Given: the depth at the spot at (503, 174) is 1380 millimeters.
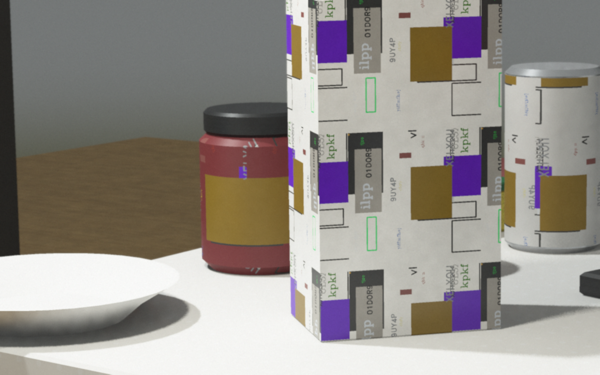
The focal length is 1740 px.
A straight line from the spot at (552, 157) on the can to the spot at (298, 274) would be 249 millimeters long.
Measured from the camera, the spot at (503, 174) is 1380 millimeters away.
